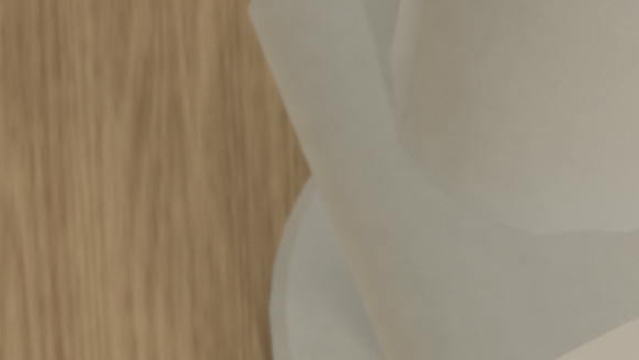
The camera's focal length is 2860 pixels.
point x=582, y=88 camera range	481 mm.
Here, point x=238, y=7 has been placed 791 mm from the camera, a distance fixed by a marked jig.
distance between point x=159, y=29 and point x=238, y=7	23 mm.
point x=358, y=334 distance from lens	716 mm.
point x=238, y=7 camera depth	791 mm.
